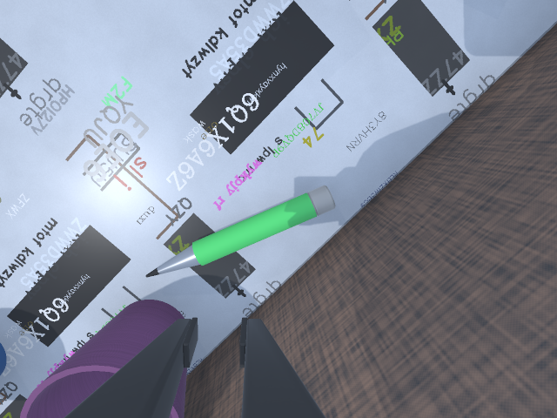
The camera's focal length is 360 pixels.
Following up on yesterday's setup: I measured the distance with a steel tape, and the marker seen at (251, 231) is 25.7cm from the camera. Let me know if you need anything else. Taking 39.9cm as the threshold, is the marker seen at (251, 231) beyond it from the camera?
No.
